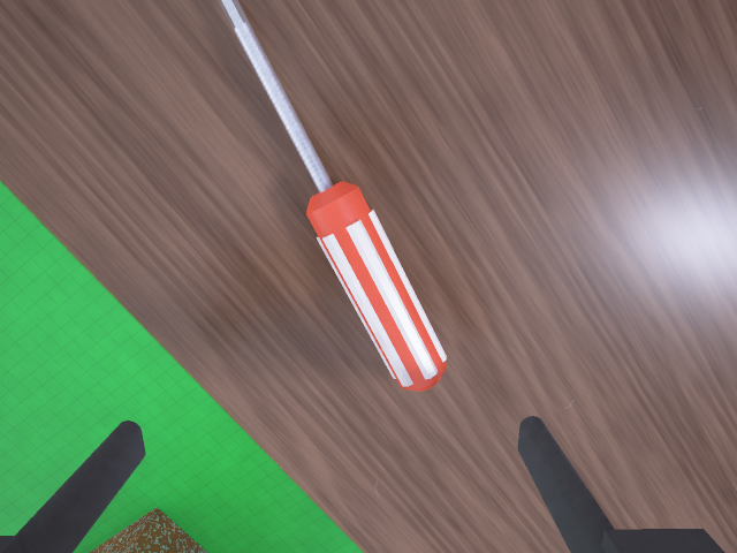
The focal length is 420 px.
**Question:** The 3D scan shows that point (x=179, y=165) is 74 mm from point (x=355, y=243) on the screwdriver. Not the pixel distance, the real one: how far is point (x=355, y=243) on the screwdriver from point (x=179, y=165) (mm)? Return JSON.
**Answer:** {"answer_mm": 74}

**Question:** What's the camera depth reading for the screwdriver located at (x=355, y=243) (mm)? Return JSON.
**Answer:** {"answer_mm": 143}

